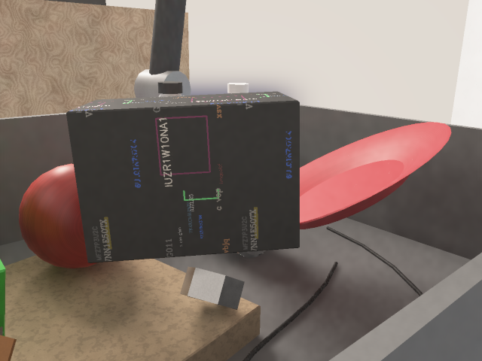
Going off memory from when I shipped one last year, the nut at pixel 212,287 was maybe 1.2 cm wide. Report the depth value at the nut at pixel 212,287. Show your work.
Physical span ≈ 1.6 cm
Endpoints: (208, 301), (216, 273)
Apparent span = √((216 − 208)² + (301 − 273)²) = 29 px
Focal length ≈ 440 px
Distance from the camera = focal length × physical span / apparent span = 440 × 1.6 / 29 = 24.3 cm
